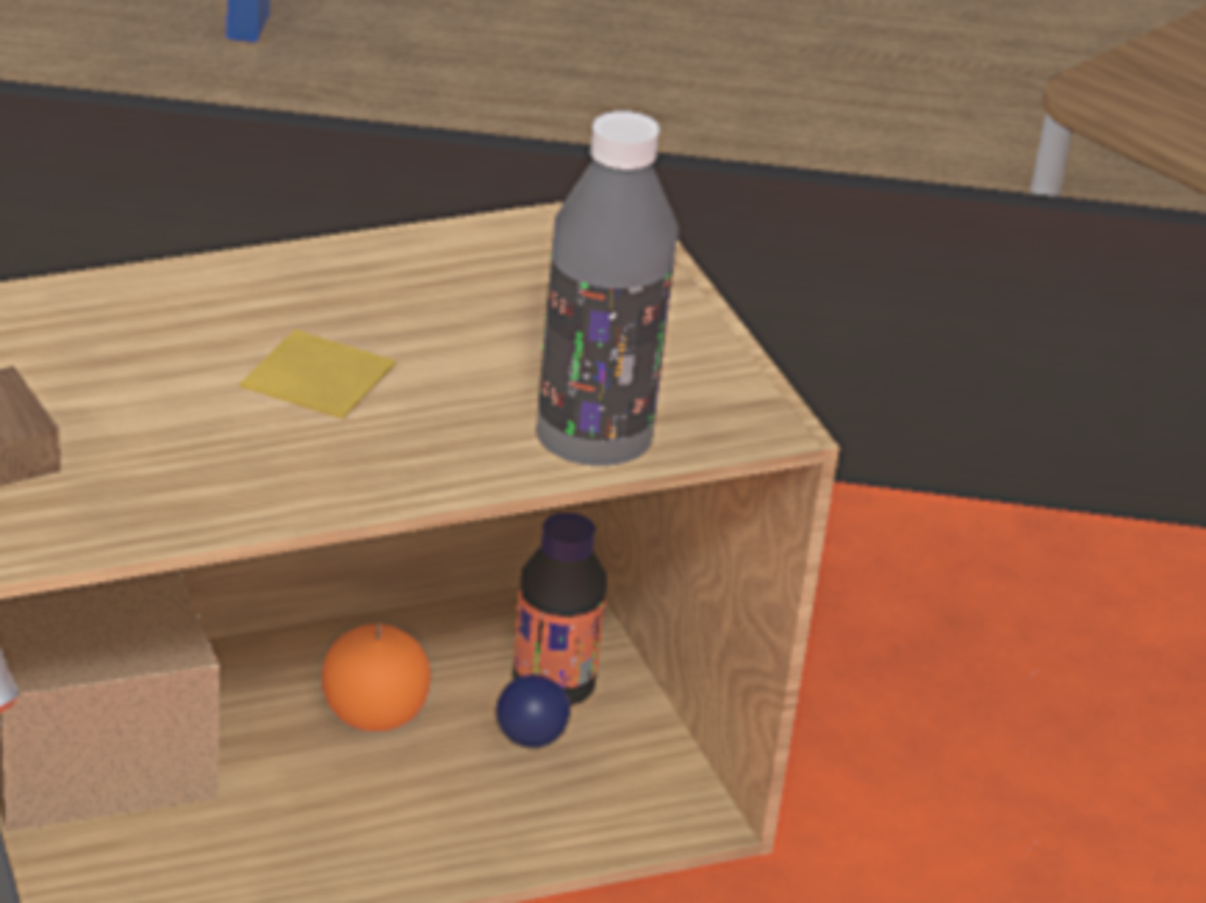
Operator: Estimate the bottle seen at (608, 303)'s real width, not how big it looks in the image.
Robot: Roughly 6 centimeters
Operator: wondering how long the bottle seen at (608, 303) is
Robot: Roughly 18 centimeters
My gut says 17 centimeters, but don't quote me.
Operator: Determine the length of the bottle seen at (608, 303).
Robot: Roughly 18 centimeters
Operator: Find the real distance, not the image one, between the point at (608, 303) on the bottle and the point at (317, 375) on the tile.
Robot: Roughly 18 centimeters
